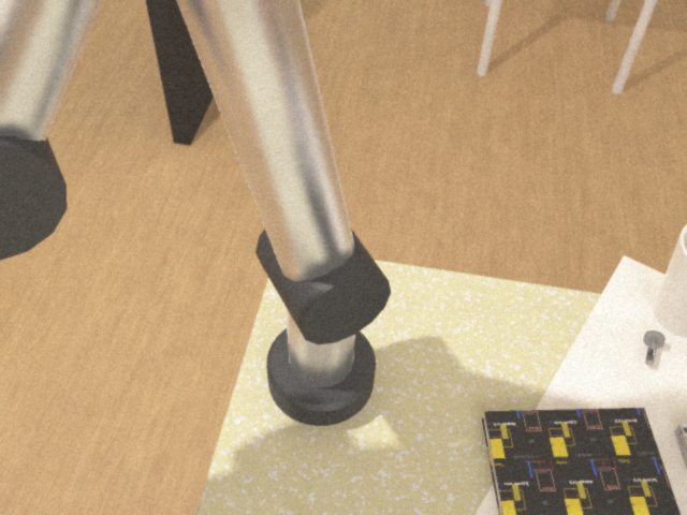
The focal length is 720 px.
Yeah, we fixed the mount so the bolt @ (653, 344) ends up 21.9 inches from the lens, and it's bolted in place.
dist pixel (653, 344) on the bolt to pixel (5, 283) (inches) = 42.2
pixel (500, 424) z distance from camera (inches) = 20
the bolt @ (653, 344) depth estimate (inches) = 21.9
